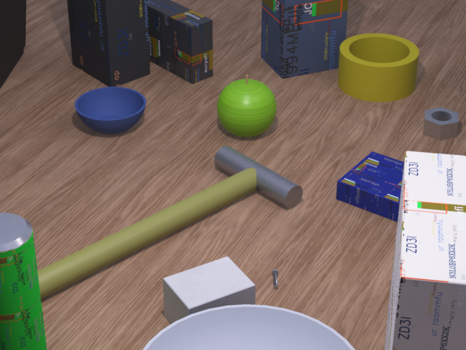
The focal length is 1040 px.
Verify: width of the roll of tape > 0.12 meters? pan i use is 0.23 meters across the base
No.
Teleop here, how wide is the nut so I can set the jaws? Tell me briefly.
Maybe 0.04 meters.
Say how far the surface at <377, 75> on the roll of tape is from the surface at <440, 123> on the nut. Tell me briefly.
About 0.11 meters apart.
